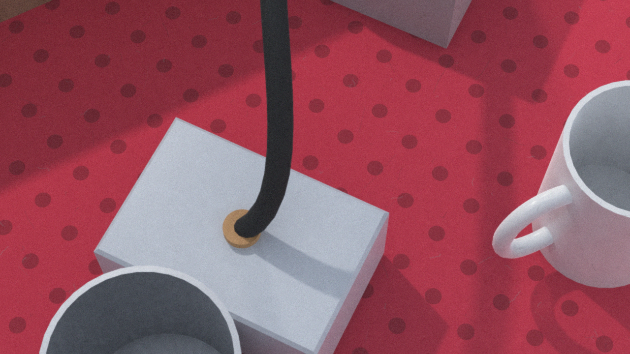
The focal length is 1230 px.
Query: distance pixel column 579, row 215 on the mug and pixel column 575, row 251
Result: 3.9 cm
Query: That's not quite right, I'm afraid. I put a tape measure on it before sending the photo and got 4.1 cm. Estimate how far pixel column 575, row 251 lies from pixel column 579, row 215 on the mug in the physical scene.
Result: 4.1 cm
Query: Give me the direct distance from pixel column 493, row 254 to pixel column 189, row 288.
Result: 19.8 cm
